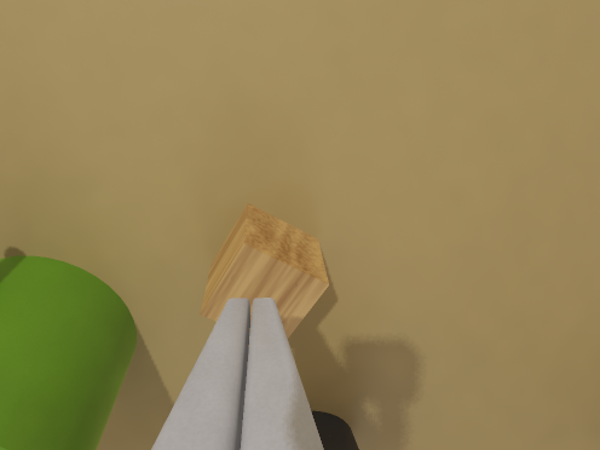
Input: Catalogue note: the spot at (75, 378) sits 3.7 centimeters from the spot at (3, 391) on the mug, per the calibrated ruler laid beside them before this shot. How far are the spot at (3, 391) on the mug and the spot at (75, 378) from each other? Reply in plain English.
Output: The direct distance between the spot at (3, 391) on the mug and the spot at (75, 378) works out to 3.7 centimeters.
